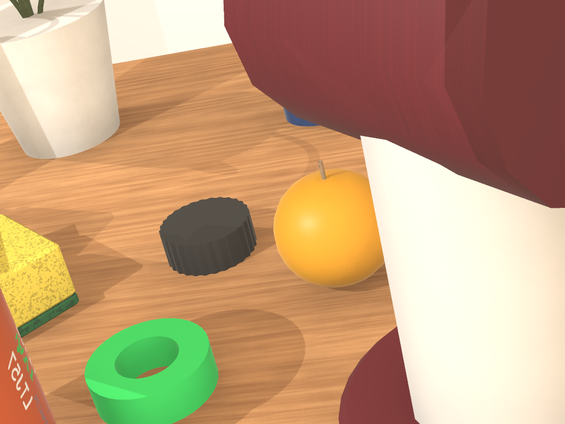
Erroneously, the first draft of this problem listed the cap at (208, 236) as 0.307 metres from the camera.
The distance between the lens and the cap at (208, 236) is 0.583 metres.
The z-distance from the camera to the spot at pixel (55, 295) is 0.578 metres.
